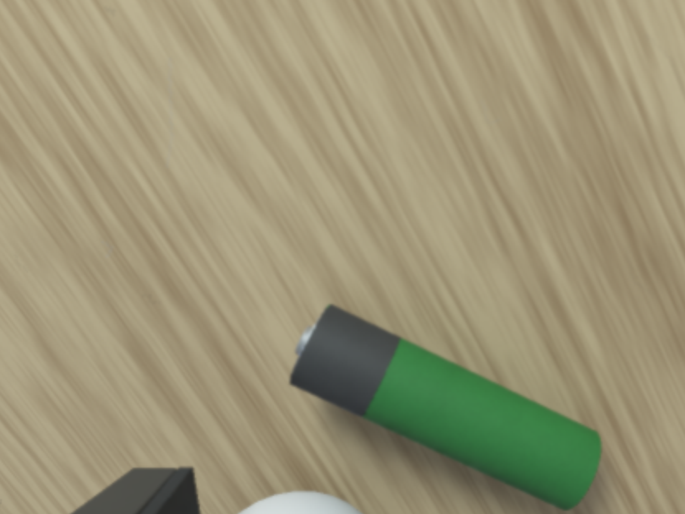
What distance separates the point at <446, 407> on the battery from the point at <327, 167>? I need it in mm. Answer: 42 mm
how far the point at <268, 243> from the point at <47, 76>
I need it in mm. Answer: 41 mm
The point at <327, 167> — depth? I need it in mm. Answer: 103 mm
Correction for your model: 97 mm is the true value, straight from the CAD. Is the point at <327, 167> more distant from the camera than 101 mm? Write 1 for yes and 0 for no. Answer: 0
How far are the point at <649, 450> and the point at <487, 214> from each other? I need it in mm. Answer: 49 mm
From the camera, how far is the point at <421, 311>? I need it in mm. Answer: 99 mm
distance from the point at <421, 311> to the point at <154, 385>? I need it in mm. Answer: 47 mm
